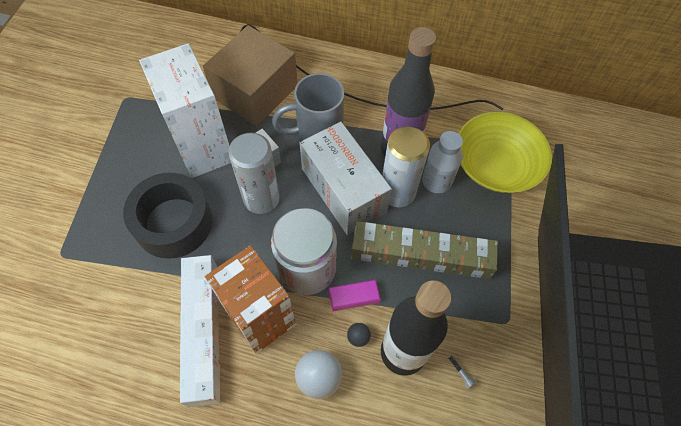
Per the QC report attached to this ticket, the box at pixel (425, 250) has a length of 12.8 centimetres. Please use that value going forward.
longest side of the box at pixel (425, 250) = 12.8 centimetres
